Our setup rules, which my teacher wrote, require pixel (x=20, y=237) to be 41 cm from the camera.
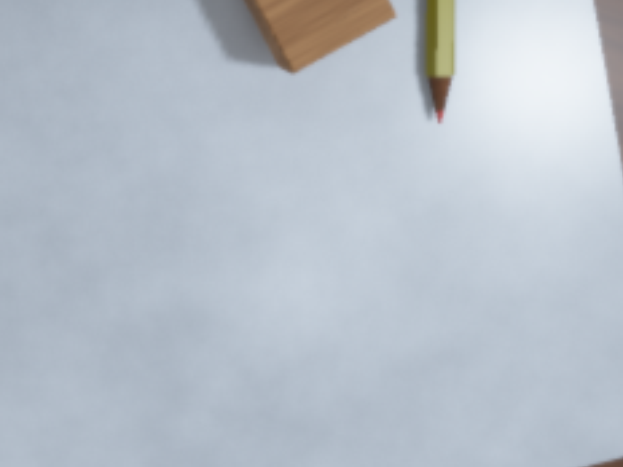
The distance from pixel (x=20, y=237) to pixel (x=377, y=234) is 14 cm.
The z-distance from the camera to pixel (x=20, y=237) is 33.2 cm.
